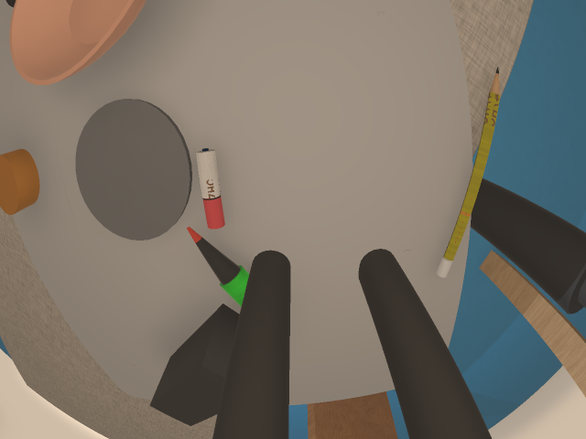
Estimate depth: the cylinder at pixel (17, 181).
123 millimeters

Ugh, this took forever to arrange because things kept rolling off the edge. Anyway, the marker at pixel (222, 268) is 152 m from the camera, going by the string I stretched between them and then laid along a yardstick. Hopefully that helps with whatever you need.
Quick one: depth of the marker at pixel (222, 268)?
I think there's been a mix-up: it looks like 152 millimeters, not 152 m.

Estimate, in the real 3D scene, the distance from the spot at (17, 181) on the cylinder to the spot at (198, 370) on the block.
189 millimeters

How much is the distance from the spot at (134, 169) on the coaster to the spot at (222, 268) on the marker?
81 millimeters

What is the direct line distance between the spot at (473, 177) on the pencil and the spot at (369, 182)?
69 millimeters

